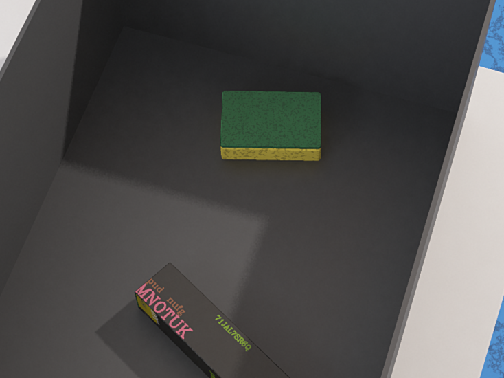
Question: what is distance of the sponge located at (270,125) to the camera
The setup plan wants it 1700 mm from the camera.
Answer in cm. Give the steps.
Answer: Real size ≈ 10.4 cm
Opposite edges: (221, 124), (321, 126)
Apparent size = sqrt((321 - 221)^2 + (126 - 124)^2) = 100 px
Focal length ≈ 1180 px
Depth = focal length * real size / apparent size = 1180 * 10.4 / 100 = 122.7 cm
